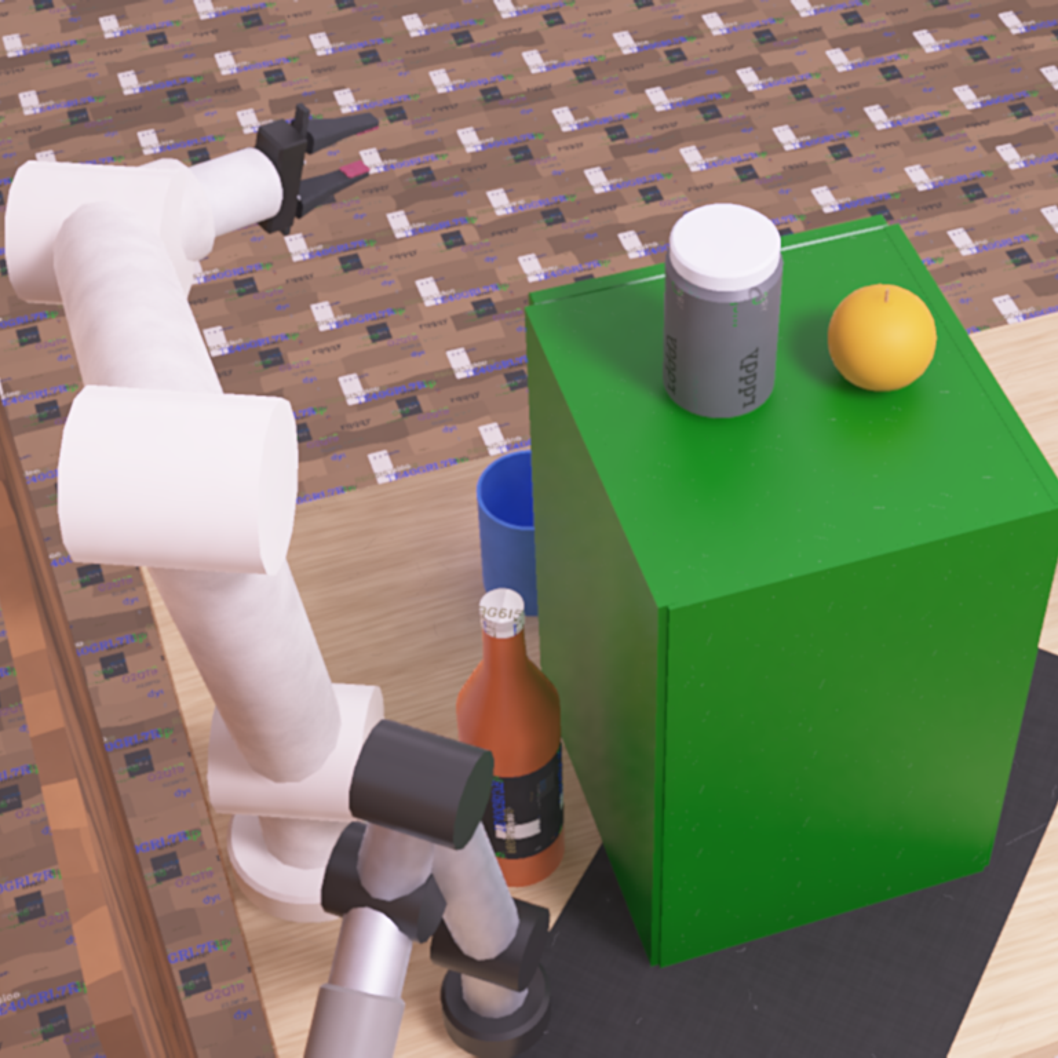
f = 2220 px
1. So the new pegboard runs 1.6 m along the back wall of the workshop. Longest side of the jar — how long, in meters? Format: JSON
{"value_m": 0.14}
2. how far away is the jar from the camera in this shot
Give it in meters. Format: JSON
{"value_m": 1.39}
